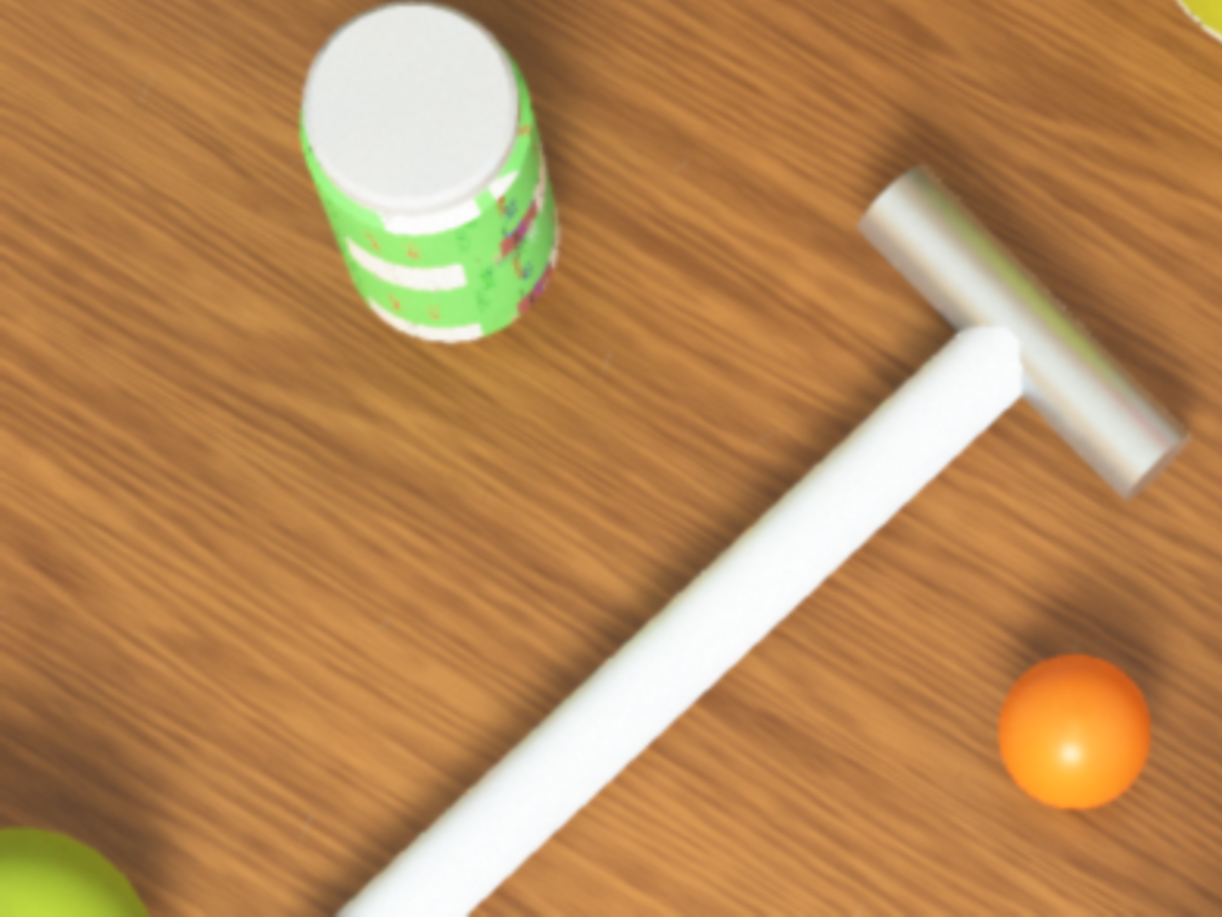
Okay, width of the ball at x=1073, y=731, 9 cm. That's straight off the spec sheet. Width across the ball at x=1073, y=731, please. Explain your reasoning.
True size ≈ 9.0 cm (as stated)
So the width is 9.0 cm.
